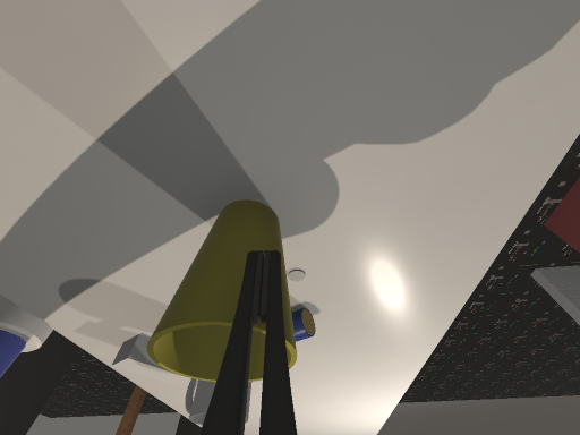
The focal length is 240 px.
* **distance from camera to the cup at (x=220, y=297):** 11.2 centimeters.
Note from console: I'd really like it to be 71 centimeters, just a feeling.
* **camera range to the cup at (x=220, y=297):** 11.2 centimeters.
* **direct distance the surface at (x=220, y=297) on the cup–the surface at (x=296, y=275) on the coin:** 14.7 centimeters.
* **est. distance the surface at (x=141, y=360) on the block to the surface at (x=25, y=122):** 30.2 centimeters.
